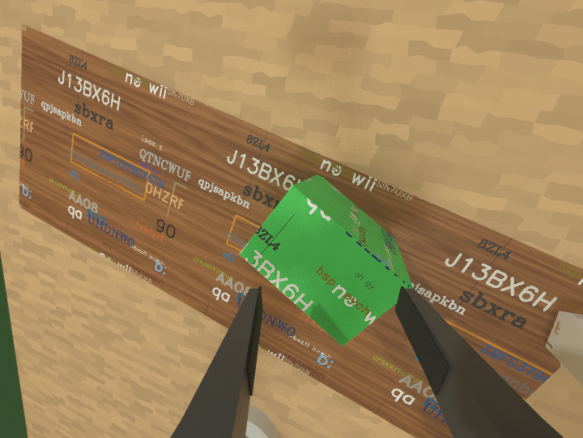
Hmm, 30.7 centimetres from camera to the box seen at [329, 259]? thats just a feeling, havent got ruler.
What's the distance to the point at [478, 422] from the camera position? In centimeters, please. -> 7.6 centimetres
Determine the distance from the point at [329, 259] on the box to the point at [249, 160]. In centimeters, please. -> 14.7 centimetres
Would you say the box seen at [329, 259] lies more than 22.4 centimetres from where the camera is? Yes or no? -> no
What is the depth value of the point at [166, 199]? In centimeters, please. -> 29.7 centimetres
